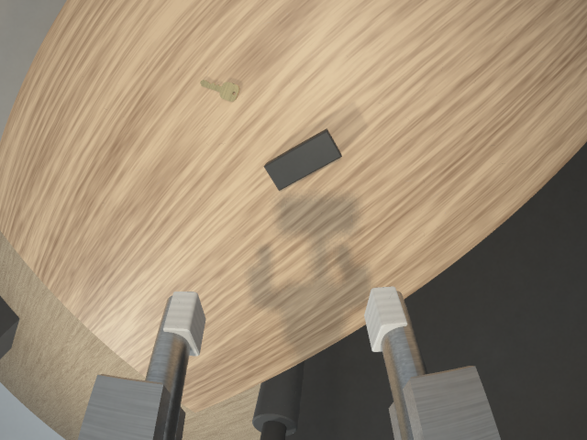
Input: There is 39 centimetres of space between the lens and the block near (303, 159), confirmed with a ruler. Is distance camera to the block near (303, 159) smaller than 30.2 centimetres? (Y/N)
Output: N
